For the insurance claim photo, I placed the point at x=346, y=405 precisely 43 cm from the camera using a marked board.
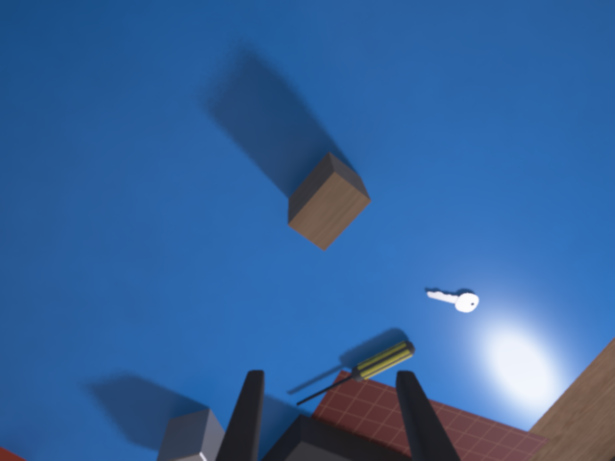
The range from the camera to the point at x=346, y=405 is 43 cm.
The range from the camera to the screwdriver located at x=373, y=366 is 39 cm.
